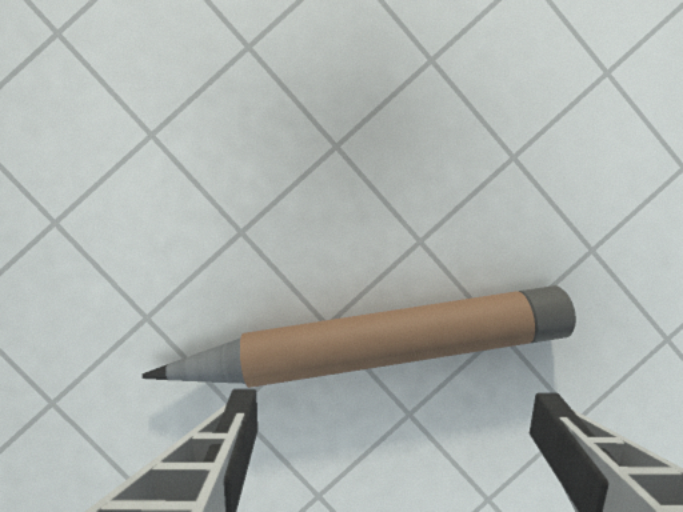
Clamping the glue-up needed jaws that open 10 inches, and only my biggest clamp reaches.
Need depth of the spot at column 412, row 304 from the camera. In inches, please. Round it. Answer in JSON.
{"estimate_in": 6}
